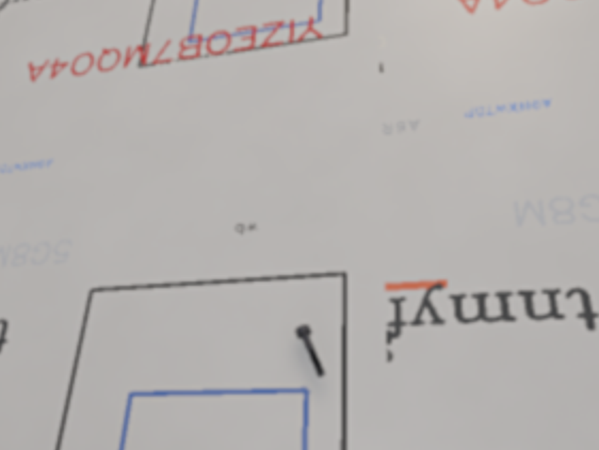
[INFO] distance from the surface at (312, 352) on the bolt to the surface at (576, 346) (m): 0.111
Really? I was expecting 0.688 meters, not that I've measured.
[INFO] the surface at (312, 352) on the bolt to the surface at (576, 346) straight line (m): 0.111
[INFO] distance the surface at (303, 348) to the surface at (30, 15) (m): 0.353
